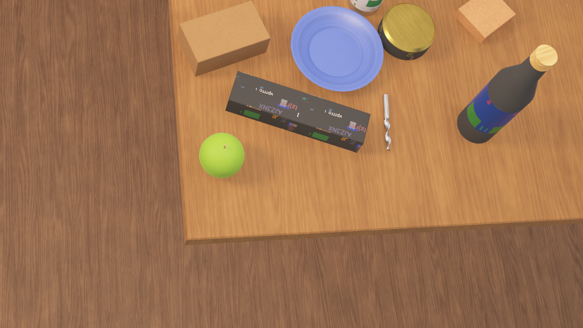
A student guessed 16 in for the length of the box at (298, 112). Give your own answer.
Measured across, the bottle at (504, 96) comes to 2 in.
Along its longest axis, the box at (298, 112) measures 8 in.
